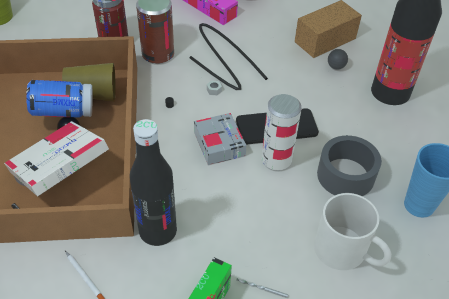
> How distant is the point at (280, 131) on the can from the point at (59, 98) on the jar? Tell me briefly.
Just about 37.1 centimeters.
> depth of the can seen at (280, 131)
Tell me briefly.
90.7 centimeters or so.
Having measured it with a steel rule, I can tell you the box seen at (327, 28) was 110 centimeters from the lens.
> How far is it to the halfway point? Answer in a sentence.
Going by the figure you gave, it's 55 centimeters.
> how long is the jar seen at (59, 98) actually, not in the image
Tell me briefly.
10.3 centimeters end to end.
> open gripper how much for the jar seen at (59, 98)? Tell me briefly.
5.7 centimeters
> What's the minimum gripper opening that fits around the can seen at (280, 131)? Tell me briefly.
4.9 centimeters
